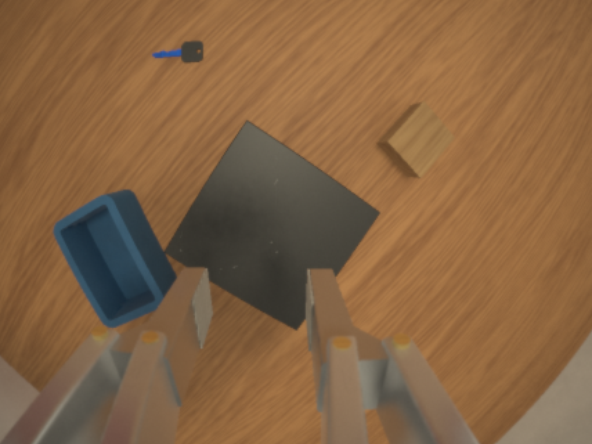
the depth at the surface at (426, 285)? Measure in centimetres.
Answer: 32.6 centimeters.
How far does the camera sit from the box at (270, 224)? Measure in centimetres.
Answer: 22.2 centimeters.
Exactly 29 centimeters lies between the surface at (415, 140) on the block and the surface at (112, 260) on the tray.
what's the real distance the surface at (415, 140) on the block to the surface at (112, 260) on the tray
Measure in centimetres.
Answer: 29 centimeters.
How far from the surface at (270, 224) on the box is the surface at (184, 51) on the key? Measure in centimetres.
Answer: 17.1 centimeters.
